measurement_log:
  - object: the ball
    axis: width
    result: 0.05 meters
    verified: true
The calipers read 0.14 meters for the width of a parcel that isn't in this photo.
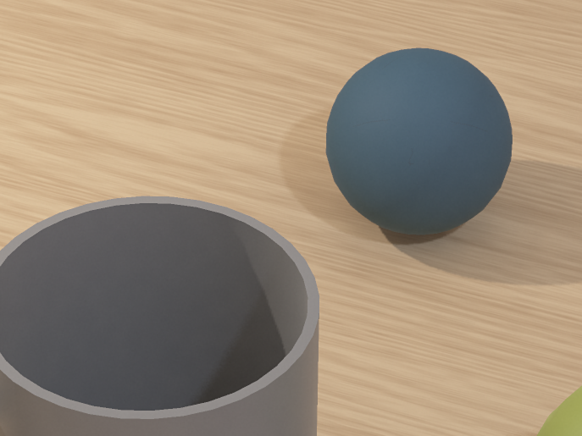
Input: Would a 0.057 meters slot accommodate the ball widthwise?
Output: Yes.
